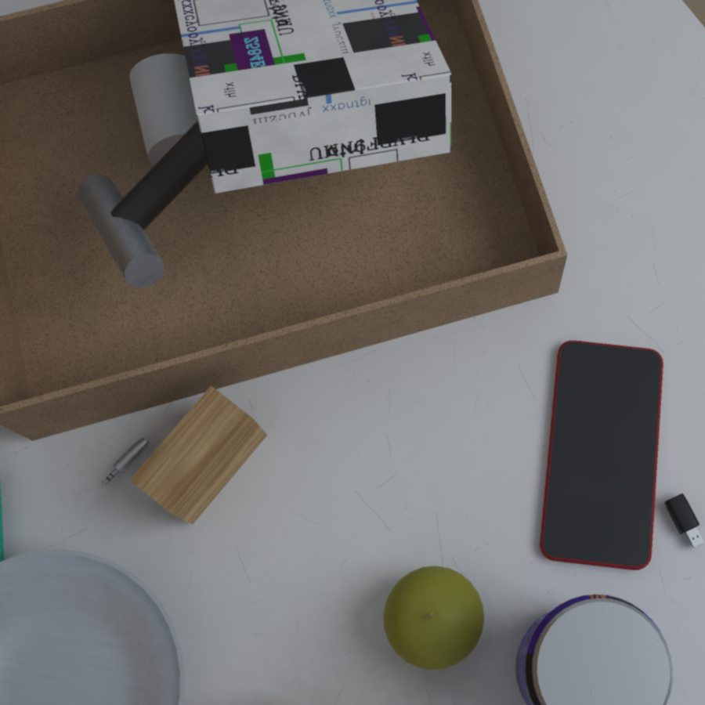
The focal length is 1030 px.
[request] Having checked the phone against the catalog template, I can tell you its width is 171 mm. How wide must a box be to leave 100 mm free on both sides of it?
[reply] That would be 371 mm.
